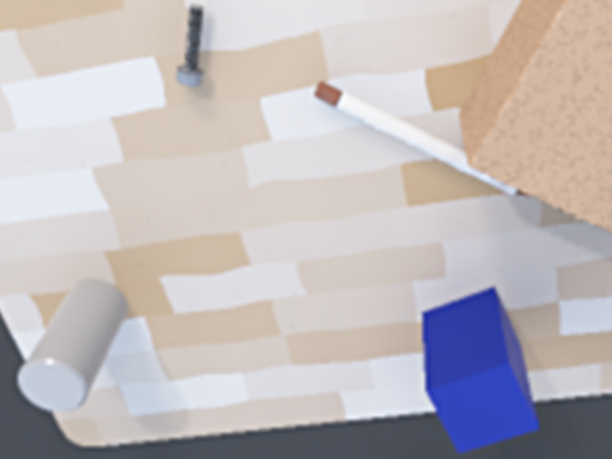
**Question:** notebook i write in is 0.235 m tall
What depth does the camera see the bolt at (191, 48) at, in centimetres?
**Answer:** ~33.9cm

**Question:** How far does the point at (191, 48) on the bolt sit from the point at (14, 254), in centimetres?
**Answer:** ~14.7cm

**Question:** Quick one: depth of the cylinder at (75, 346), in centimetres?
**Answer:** ~36.2cm

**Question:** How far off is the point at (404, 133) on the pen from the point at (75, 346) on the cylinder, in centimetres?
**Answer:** ~17.5cm

